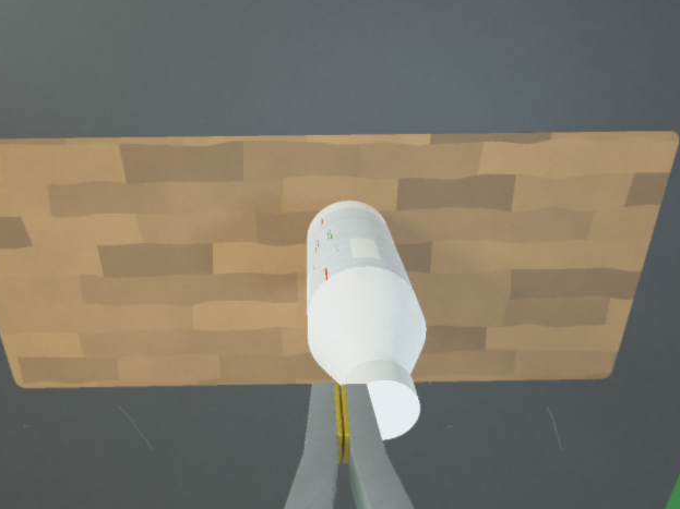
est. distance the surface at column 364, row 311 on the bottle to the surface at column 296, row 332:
17.2 centimeters.
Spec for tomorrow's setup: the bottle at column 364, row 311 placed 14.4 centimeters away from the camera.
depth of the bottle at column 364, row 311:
22.6 centimeters.
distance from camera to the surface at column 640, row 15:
31.2 centimeters.
